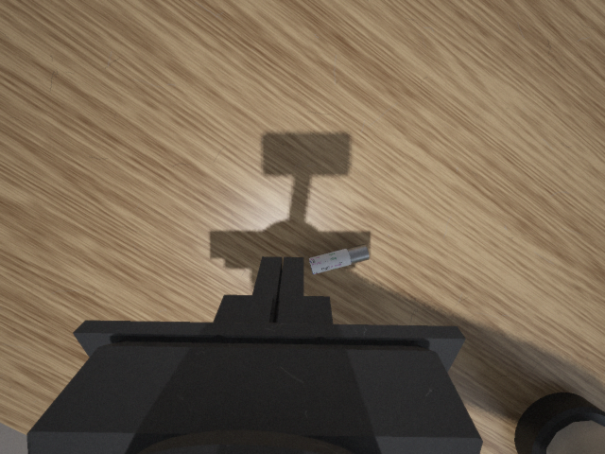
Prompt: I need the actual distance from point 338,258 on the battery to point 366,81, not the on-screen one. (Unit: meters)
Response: roughly 0.149 metres

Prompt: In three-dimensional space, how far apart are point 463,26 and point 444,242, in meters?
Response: roughly 0.181 metres

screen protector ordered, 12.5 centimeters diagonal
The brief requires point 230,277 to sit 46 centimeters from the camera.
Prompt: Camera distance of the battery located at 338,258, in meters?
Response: roughly 0.197 metres

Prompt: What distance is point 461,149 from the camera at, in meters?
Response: roughly 0.206 metres

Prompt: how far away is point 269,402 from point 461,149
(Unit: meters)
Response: roughly 0.236 metres

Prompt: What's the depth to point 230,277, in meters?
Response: roughly 0.208 metres

